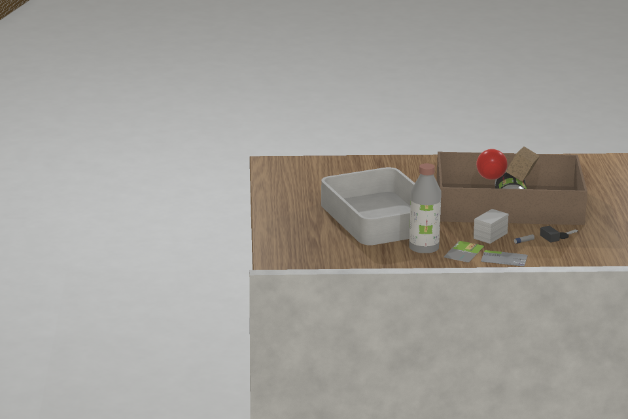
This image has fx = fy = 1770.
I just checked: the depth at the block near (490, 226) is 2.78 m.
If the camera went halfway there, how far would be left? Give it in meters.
1.39
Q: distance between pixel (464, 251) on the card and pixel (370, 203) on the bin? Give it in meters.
0.23
